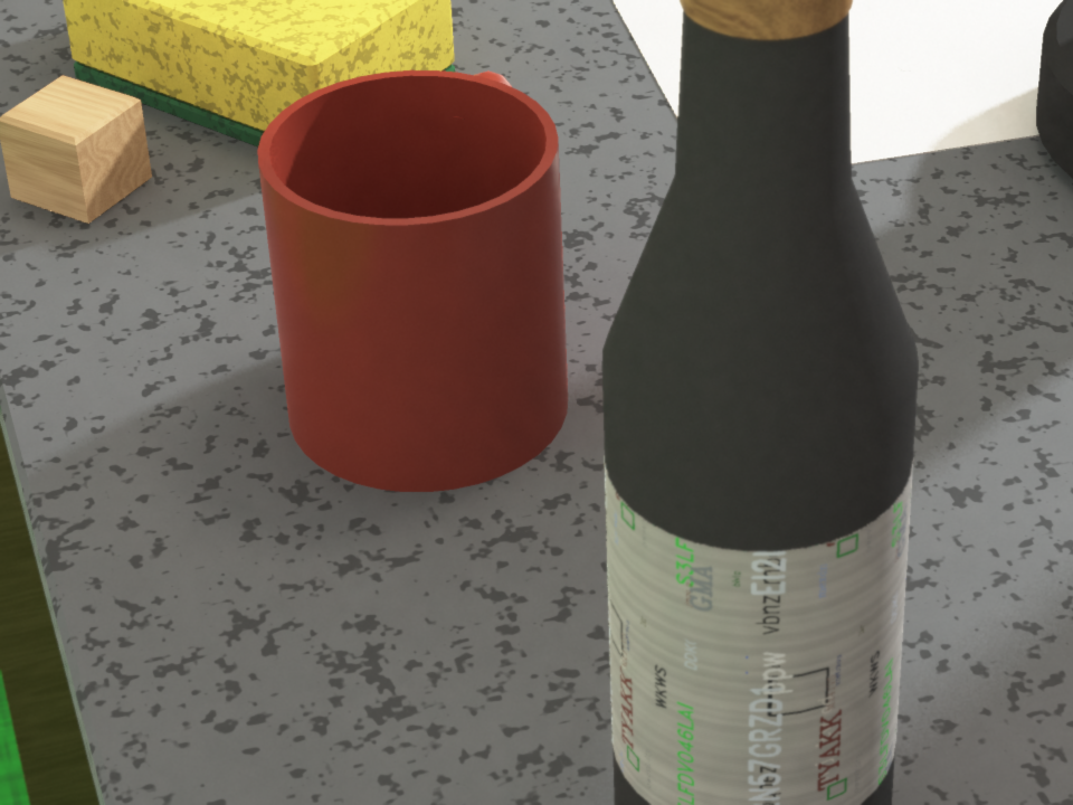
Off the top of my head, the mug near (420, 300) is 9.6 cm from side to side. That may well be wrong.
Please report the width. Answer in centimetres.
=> 7.4 cm.
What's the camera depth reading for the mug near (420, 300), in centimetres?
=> 64.3 cm.
